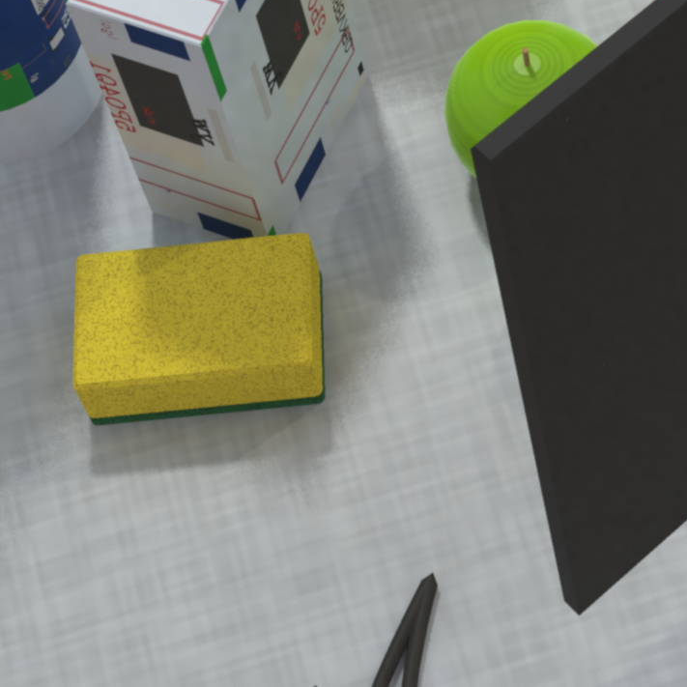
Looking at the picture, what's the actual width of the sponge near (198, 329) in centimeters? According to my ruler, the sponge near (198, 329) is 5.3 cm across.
From what you told me, 5.3 cm.

